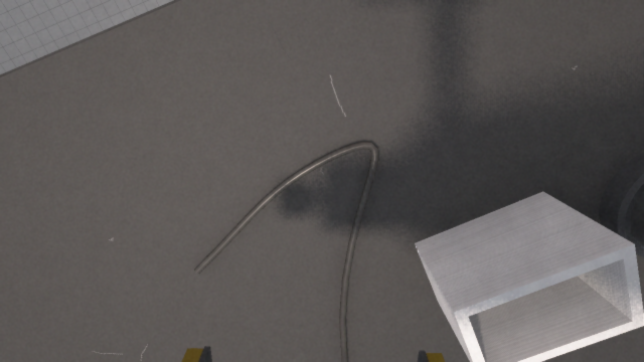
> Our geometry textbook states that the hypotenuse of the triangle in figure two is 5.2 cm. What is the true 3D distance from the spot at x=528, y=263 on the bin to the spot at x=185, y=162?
23.7 cm
